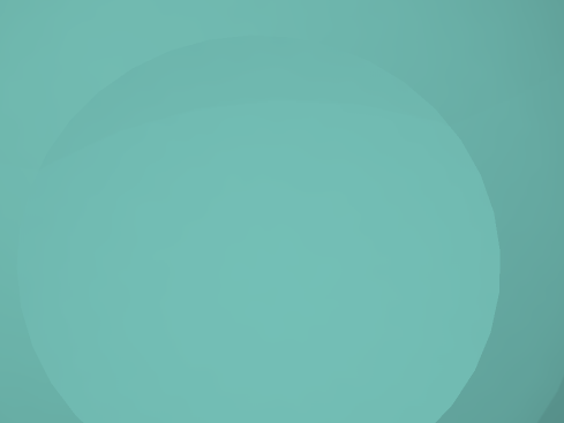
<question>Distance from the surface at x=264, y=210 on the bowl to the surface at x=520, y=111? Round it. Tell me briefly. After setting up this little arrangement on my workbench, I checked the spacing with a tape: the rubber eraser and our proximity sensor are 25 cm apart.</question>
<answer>My estimate is 4 cm.</answer>
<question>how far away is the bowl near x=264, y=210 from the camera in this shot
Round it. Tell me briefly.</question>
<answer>Around 38 cm.</answer>
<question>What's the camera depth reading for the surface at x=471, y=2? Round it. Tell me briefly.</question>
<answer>38 cm.</answer>
